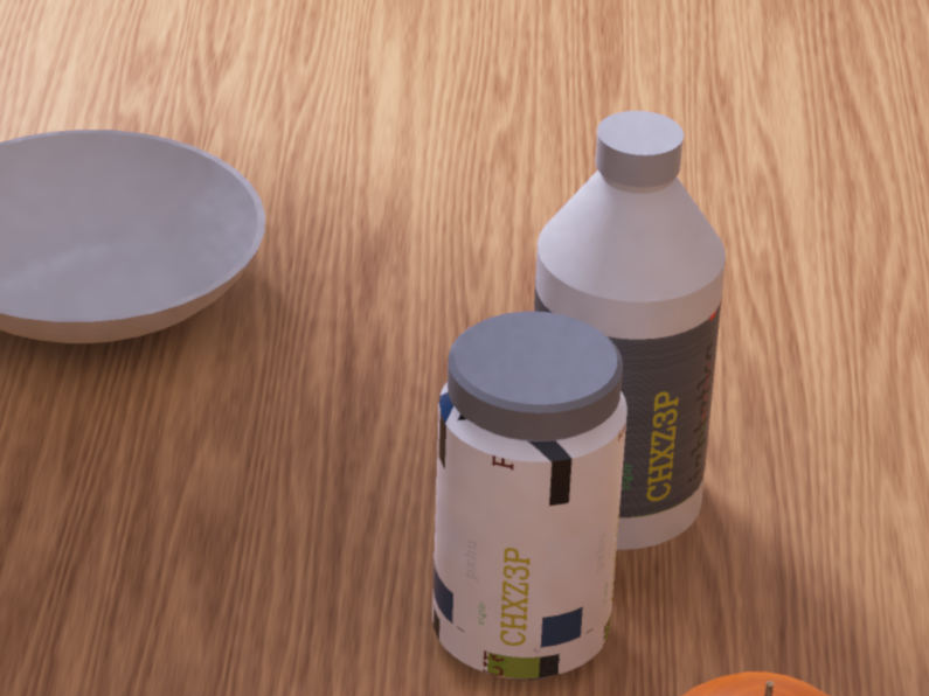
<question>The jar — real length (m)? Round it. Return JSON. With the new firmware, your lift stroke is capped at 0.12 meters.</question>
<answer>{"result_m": 0.13}</answer>
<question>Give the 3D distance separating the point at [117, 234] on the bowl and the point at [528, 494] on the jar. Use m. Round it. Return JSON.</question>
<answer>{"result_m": 0.33}</answer>
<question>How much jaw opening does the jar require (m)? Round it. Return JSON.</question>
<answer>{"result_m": 0.06}</answer>
